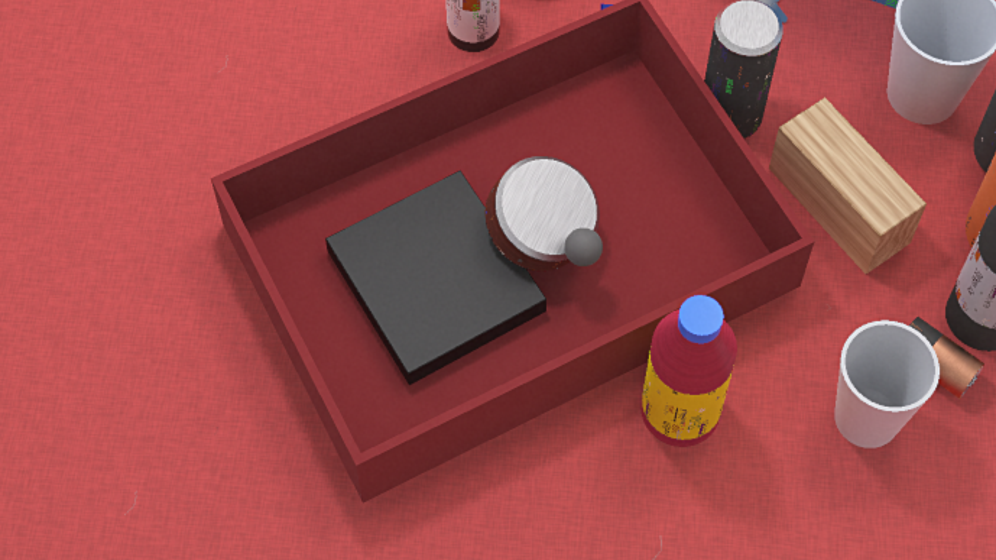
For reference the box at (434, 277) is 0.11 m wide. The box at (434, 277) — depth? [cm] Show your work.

True size ≈ 11.0 cm (your figure)
Edges: (368, 315), (491, 241)
Apparent size = √((491 - 368)² + (315 - 241)²) = 144 px
Focal length ≈ 1820 px
Distance from the camera = focal length · true size / apparent size = 1820 · 11.0 / 144 = 139.0 cm
